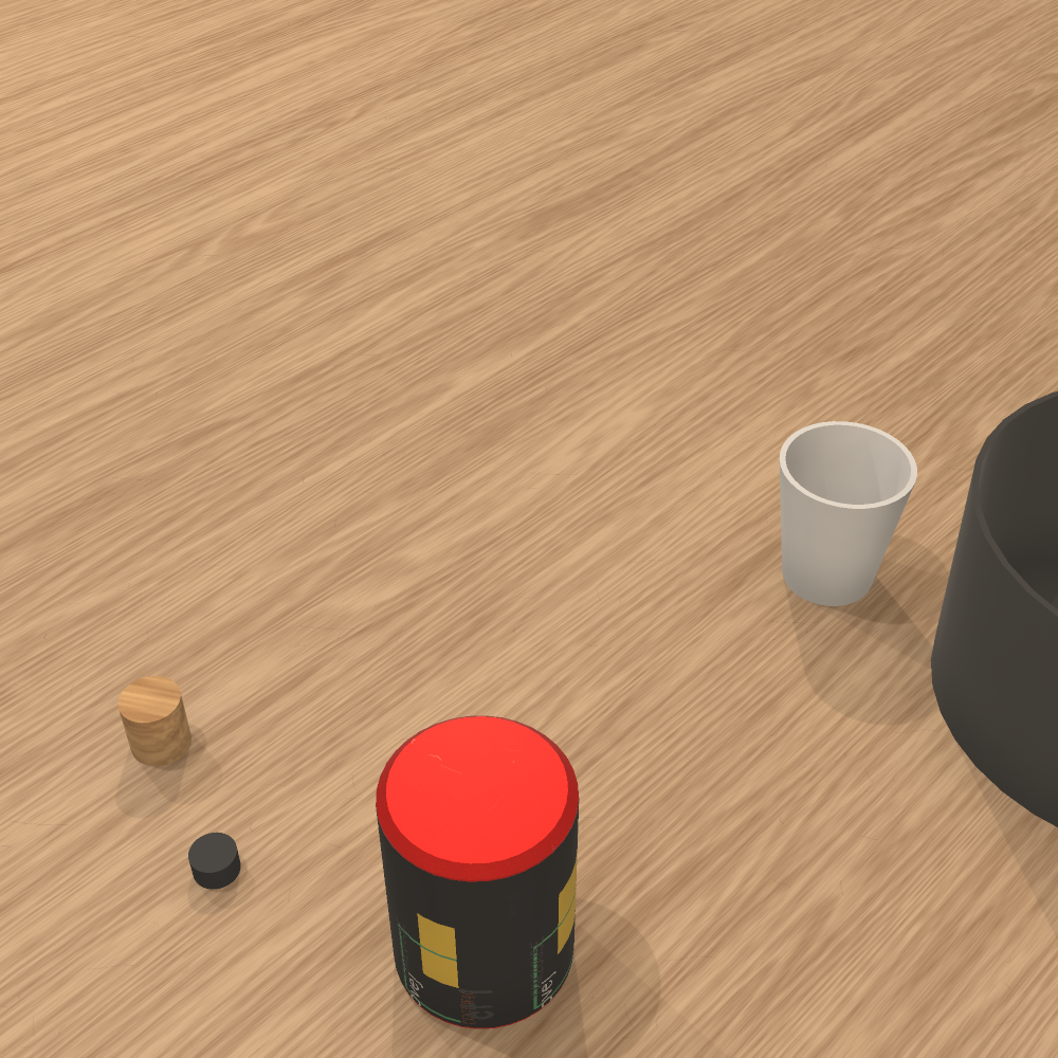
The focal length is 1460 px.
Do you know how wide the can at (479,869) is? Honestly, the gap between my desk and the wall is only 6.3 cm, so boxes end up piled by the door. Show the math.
Distance from the camera ≈ 53.5 cm
Edge pixels: (384, 872), (576, 872)
Apparent size = 576 - 384 = 192 px
Real size = distance from the camera × apparent size / focal length = 53.5 × 192 / 1460 = 7.0 cm
